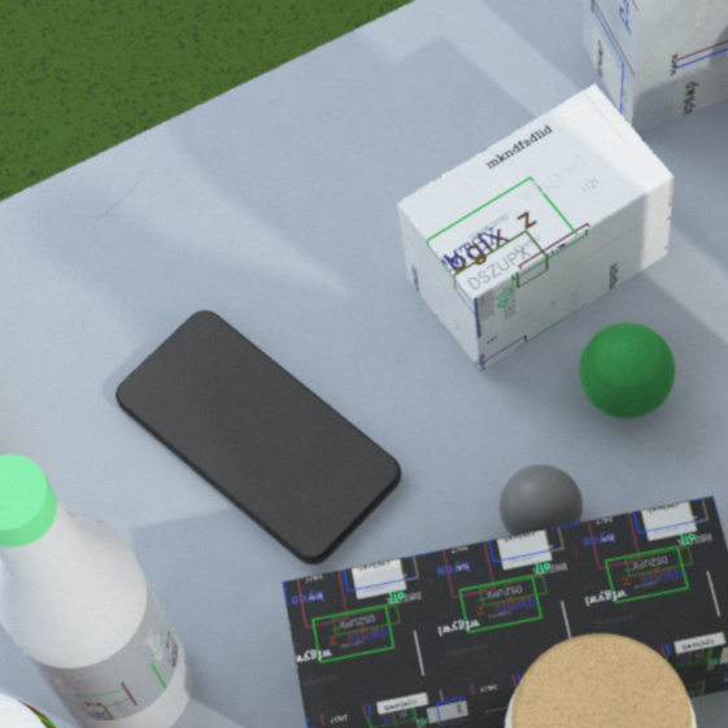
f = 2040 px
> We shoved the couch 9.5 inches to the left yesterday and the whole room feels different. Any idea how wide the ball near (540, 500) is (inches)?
1.5 inches.
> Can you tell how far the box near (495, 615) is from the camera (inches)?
35.2 inches.
